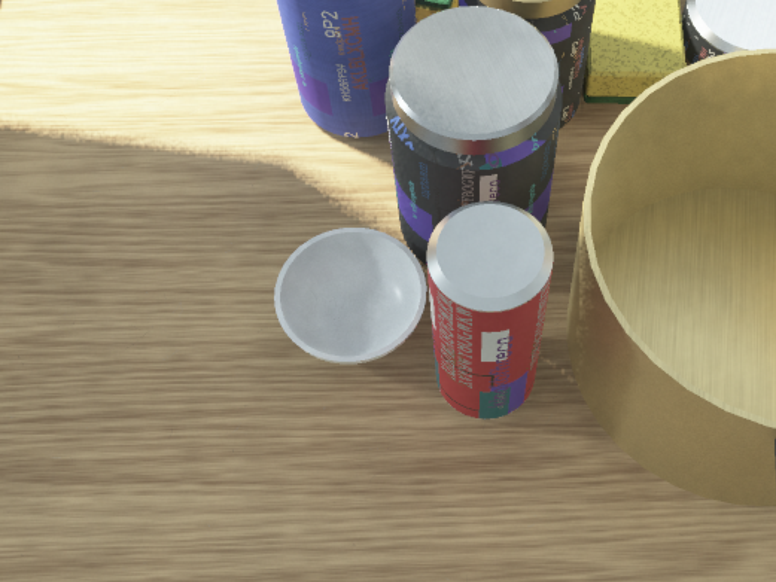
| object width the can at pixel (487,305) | 0.05 meters |
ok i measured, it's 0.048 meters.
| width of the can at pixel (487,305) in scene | 0.048 meters |
